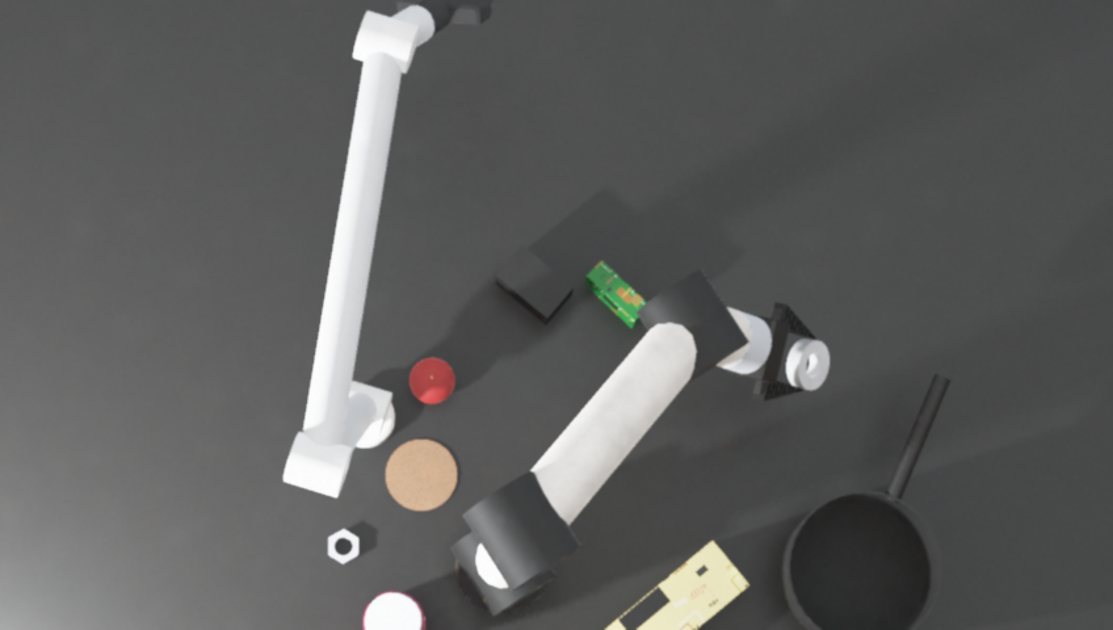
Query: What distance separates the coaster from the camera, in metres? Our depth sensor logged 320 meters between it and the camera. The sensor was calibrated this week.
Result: It looks closer to 3.84 meters, so I'd double-check that 320 meters.
